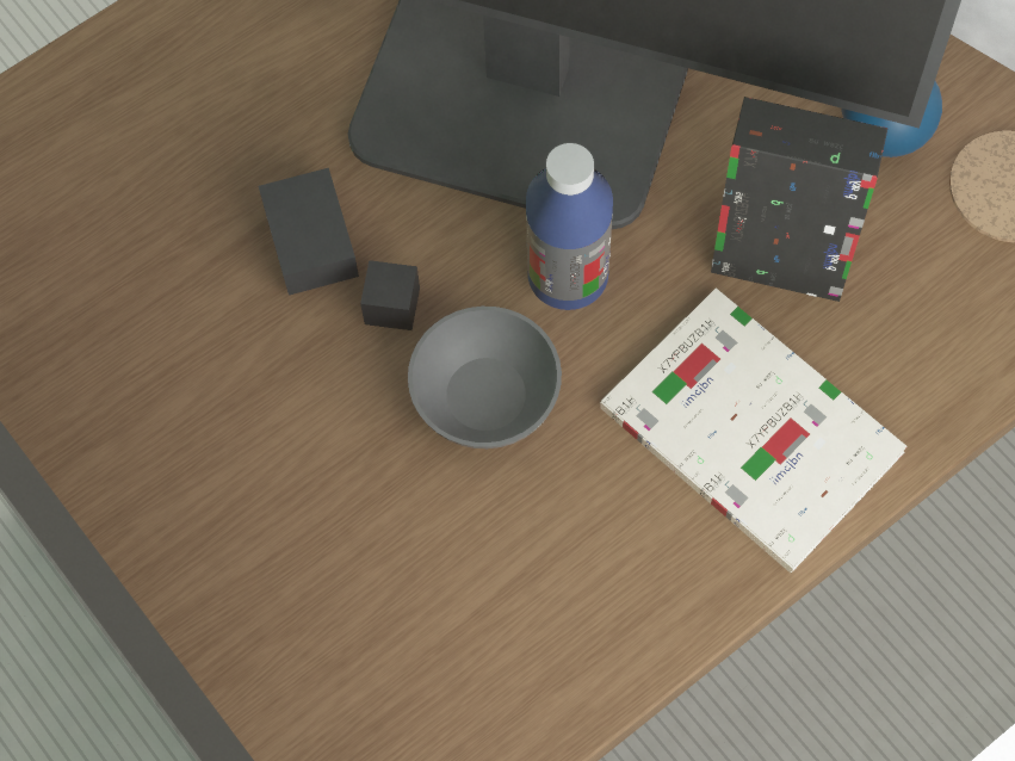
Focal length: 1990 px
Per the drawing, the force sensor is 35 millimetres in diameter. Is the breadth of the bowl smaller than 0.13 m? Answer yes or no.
yes
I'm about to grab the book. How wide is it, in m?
It's about 0.12 m across.
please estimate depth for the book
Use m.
1.34 m from the camera.
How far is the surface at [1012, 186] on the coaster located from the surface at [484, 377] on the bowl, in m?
It comes to 0.4 m.
